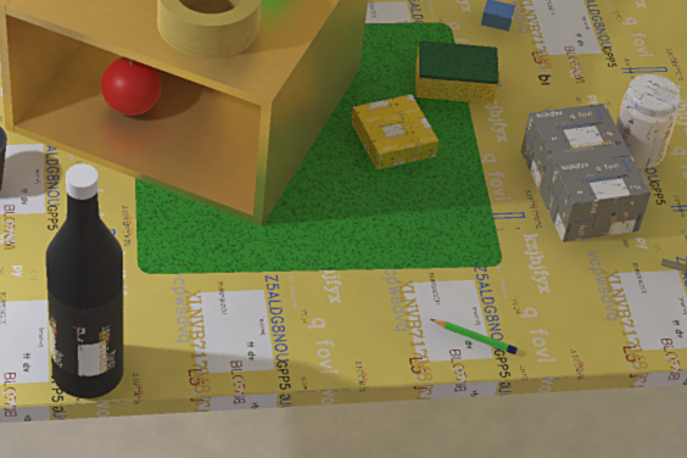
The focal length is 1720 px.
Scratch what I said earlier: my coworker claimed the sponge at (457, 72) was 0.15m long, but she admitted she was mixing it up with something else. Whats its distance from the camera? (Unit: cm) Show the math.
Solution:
Real span ≈ 10.3 cm
Opposite edges: (415, 68), (498, 75)
Apparent span = √((498 - 415)² + (75 - 68)²) = 83 px
Depth = focal length · real span / apparent span = 1720 · 10.3 / 83 = 213.4 cm
